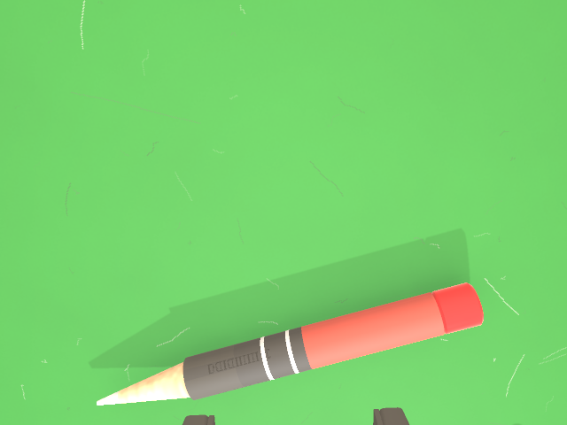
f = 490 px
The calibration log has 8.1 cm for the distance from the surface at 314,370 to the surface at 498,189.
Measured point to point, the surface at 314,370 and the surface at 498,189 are 8.1 cm apart.
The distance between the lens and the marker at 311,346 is 14.5 cm.
